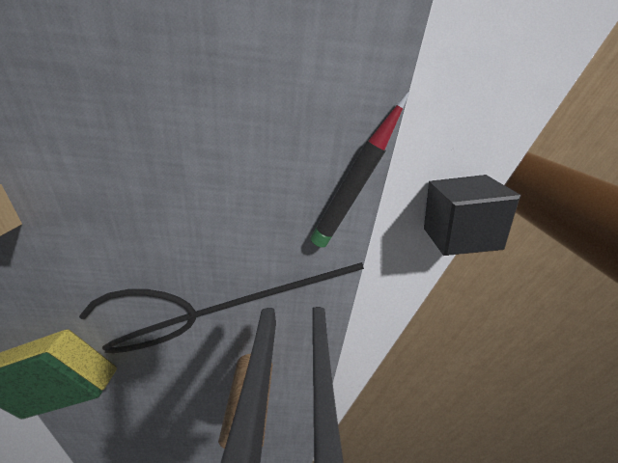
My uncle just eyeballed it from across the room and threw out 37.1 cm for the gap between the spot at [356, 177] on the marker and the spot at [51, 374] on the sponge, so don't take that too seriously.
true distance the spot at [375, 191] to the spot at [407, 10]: 8.8 cm
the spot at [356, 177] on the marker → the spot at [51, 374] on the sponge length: 27.5 cm
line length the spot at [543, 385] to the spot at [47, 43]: 269.6 cm
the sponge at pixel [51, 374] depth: 21.5 cm
